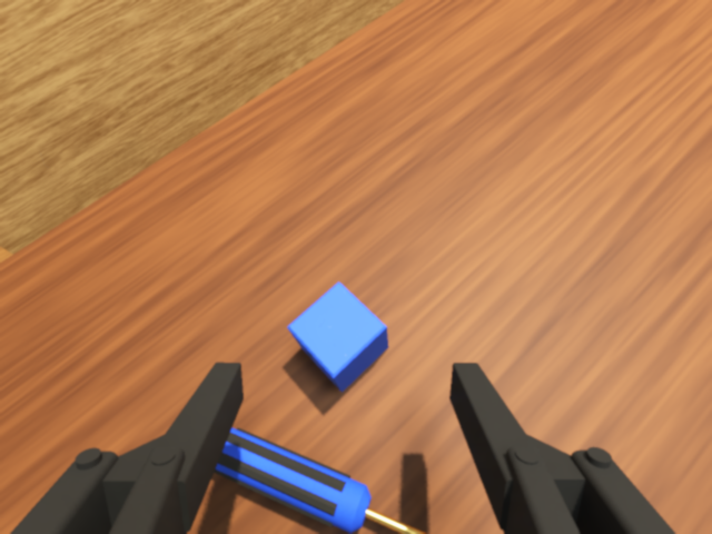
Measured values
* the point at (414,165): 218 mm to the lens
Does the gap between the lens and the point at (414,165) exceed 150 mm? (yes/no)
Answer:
Yes.
